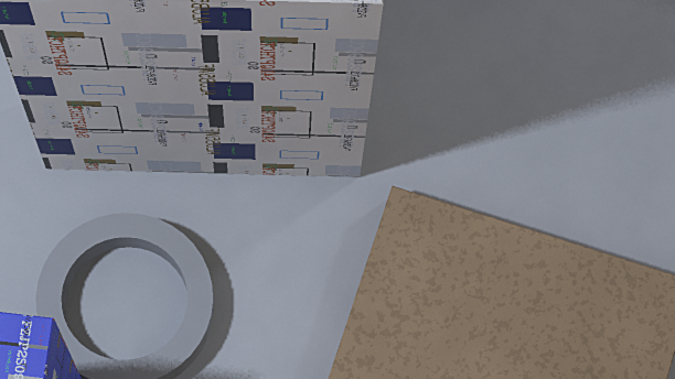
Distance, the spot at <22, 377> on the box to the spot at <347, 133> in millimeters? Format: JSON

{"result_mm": 262}

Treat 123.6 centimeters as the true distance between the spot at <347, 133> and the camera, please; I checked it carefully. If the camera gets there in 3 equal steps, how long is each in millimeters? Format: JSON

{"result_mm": 412}

